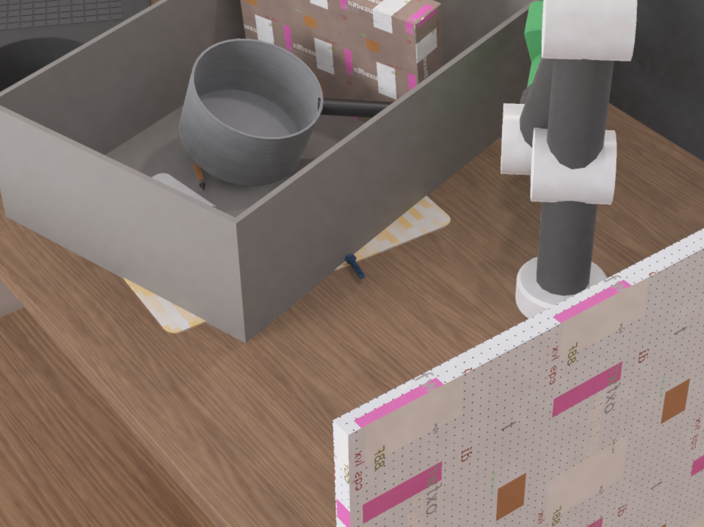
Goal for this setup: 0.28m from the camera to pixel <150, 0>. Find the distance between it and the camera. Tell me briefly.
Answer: About 2.36m from the camera.
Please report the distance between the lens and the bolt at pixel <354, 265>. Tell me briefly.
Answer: I'd estimate 1.83m.
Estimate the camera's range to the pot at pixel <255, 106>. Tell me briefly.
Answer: I'd say 2.04m.
